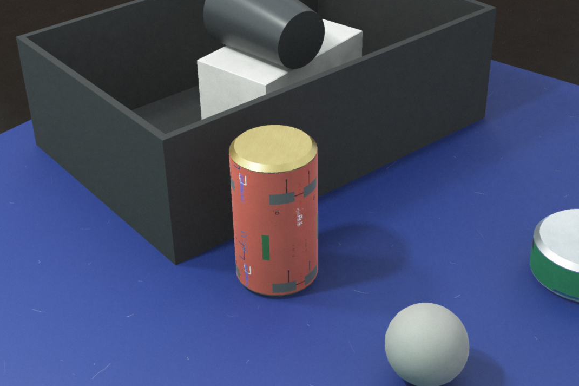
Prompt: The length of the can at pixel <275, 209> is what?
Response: About 13.3 centimetres

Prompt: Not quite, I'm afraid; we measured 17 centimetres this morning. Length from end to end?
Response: 17 centimetres

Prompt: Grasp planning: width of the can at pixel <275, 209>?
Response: About 8.2 centimetres

